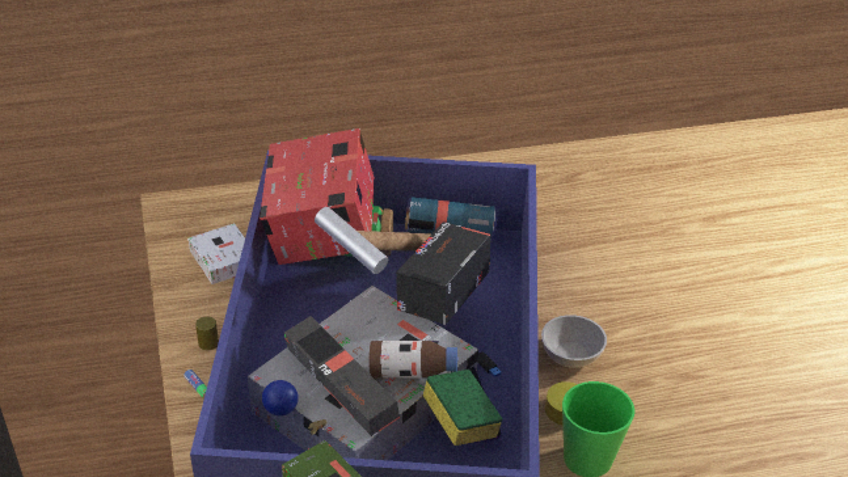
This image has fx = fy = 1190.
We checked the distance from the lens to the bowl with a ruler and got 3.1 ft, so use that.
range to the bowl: 3.1 ft.
